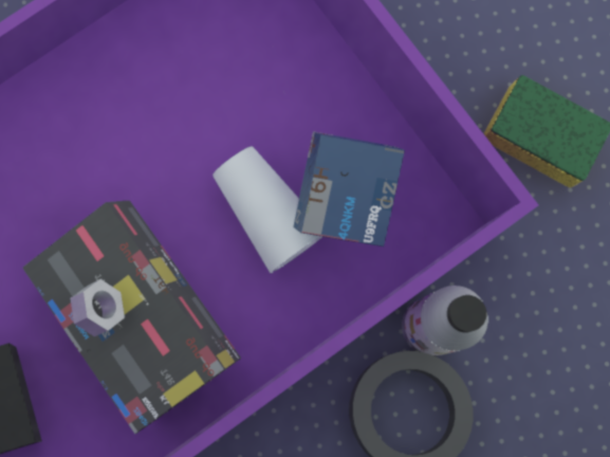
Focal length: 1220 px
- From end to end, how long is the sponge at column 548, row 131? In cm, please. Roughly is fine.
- Approximately 10 cm.
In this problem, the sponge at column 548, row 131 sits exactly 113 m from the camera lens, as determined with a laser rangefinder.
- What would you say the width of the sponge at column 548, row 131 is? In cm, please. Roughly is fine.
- Approximately 7 cm.
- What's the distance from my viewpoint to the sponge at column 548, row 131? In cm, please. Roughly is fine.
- That 113 m doesn't fit this picture. I'd estimate 113 cm.
